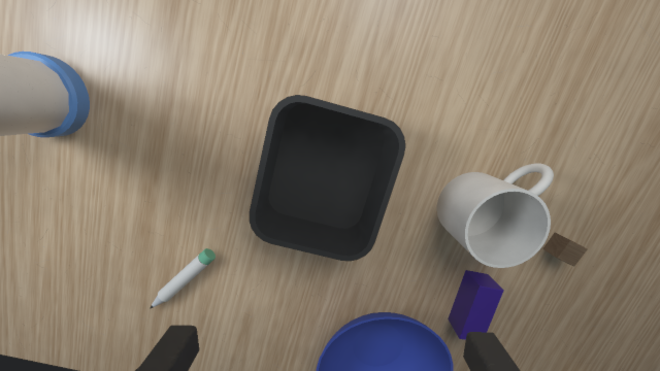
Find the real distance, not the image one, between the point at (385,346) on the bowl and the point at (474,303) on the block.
144 mm

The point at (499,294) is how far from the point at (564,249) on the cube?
97 mm

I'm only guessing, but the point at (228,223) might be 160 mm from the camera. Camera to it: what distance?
376 mm

